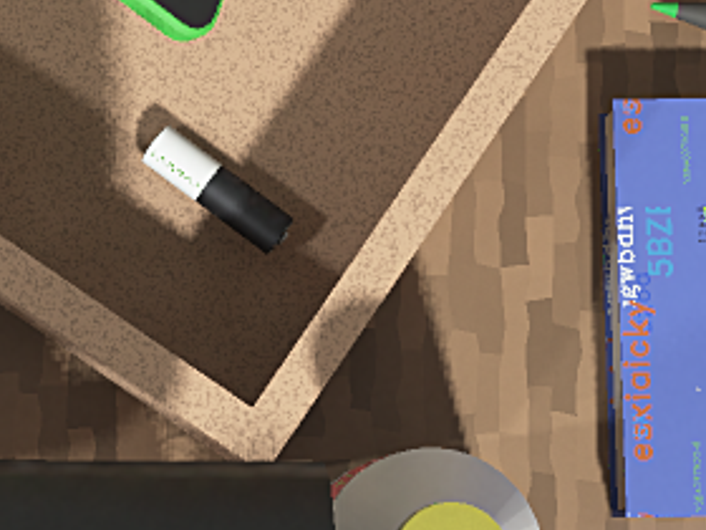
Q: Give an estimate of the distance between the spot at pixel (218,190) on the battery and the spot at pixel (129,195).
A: Approx. 31 mm.
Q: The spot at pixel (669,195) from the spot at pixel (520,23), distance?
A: Approx. 84 mm.
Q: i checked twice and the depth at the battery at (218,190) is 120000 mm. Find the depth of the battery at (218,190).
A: Roughly 717 mm. The 120000 mm figure must have the wrong number or unit.
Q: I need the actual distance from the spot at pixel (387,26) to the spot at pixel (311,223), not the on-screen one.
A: Approx. 68 mm.
